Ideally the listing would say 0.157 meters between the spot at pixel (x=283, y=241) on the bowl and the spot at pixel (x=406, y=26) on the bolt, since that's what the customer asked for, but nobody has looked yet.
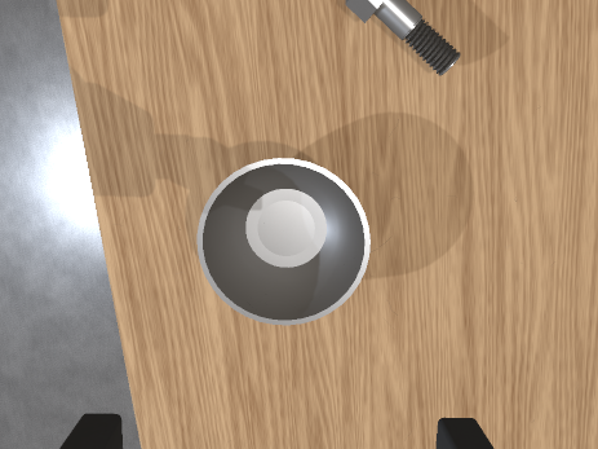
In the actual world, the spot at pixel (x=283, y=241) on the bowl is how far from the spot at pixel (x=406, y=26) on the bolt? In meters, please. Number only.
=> 0.137
